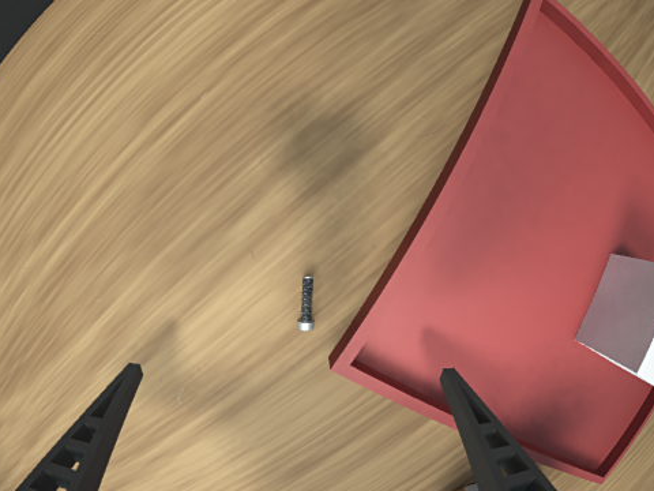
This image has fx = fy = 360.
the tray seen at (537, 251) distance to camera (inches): 6.2
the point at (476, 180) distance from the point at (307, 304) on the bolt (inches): 3.7
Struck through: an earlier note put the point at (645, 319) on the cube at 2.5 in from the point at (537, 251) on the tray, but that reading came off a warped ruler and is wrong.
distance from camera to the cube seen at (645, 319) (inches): 4.8
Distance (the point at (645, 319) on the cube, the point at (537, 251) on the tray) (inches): 2.7
